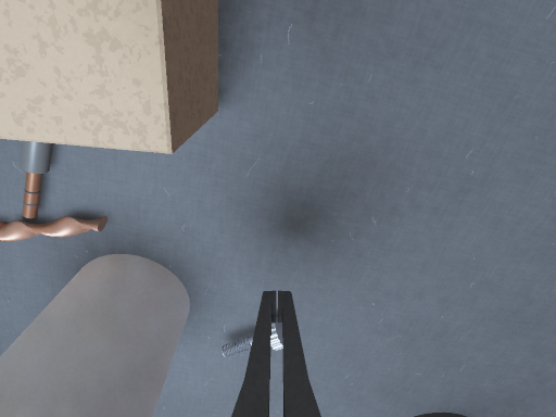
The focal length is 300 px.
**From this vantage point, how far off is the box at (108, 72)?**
roughly 69 mm

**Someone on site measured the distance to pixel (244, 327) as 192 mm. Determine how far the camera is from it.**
192 mm

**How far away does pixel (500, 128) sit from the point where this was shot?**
roughly 134 mm

